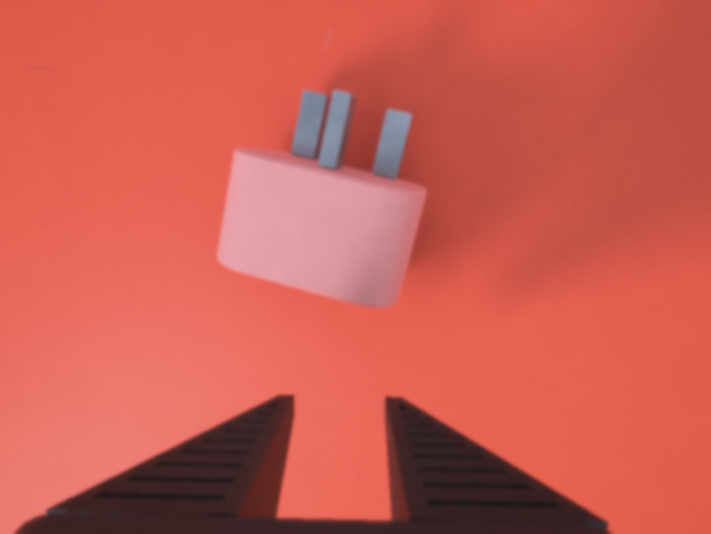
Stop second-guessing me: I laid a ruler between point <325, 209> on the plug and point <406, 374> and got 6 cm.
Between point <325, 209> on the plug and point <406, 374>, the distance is 6 cm.
